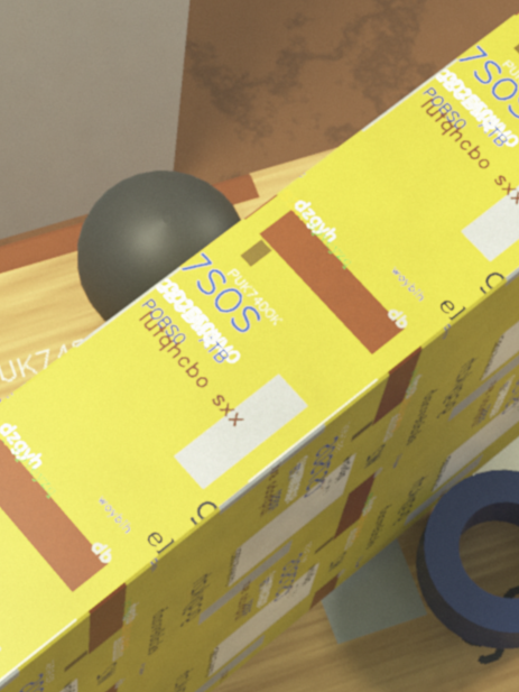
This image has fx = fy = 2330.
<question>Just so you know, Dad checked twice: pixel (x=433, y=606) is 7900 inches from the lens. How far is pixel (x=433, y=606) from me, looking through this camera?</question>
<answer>Roughly 29.5 inches. The 7900 inches figure must have the wrong number or unit.</answer>
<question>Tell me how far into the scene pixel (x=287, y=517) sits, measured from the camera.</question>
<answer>24.1 inches.</answer>
